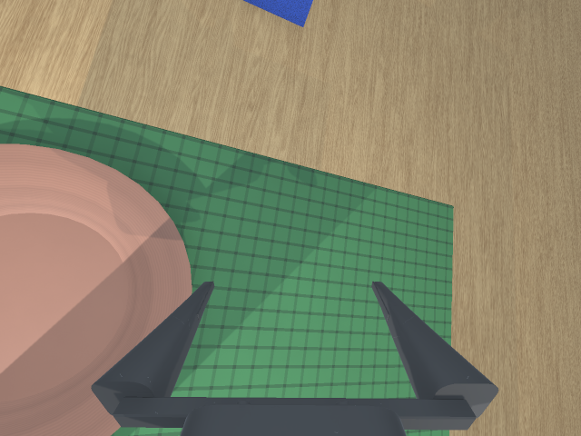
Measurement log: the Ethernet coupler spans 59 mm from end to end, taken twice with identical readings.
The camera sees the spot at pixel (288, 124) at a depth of 1048 mm.
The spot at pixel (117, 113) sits 838 mm from the camera.
